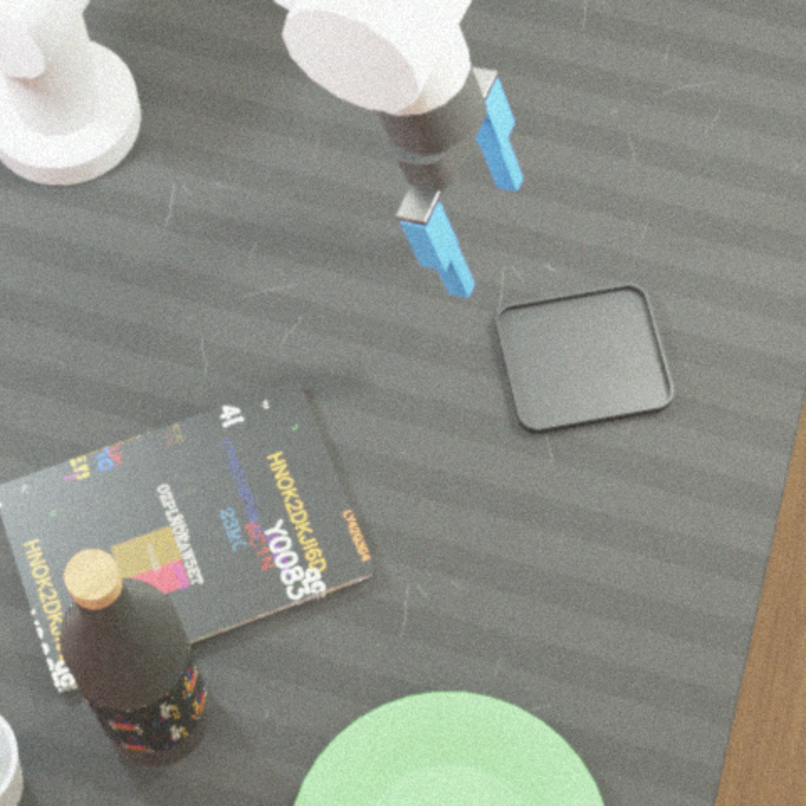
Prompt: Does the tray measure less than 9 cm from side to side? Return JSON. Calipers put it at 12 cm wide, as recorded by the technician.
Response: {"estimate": false}

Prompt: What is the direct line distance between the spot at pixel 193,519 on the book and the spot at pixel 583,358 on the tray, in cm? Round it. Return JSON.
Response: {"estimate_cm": 32}

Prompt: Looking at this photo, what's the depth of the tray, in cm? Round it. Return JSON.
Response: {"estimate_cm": 144}

